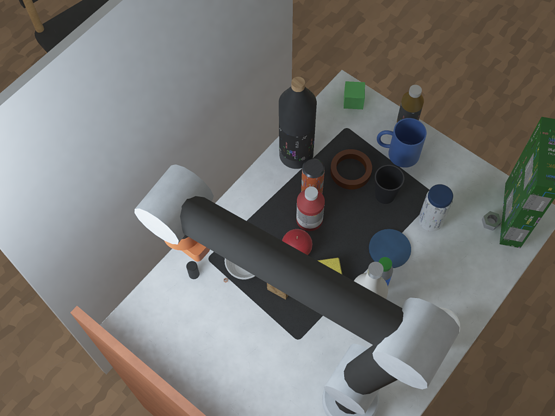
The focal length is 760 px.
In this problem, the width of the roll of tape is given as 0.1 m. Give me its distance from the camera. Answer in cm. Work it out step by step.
Actual size: about 10.0 cm, as given
Opposite edges: (330, 165), (370, 172)
Size in pixels = sqrt((370 - 330)^2 + (172 - 165)^2) = 41 px
Distance = focal length * actual size / size in pixels = 760 * 10.0 / 41 = 185.4 cm
